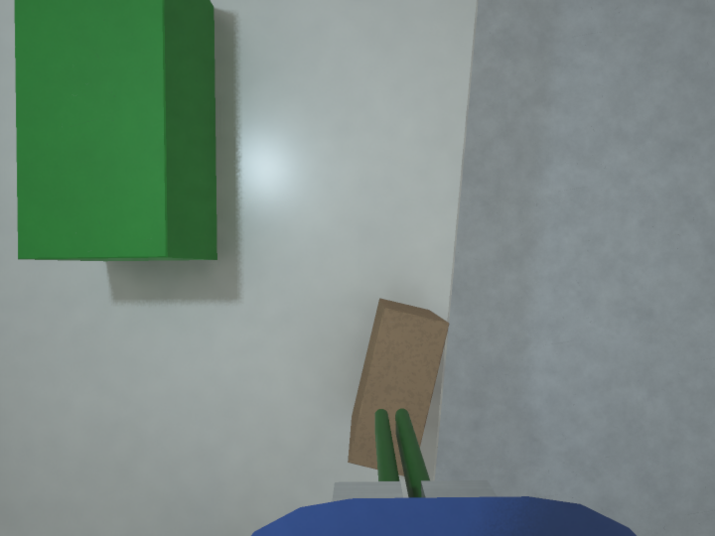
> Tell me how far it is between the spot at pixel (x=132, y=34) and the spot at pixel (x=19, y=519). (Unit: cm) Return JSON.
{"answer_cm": 38.1}
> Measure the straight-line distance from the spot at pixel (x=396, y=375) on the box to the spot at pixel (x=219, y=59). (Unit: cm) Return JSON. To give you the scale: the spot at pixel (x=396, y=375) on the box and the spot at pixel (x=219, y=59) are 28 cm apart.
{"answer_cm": 28}
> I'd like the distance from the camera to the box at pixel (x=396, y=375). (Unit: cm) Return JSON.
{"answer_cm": 21.5}
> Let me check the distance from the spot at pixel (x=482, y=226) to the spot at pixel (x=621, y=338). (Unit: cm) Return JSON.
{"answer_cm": 45.8}
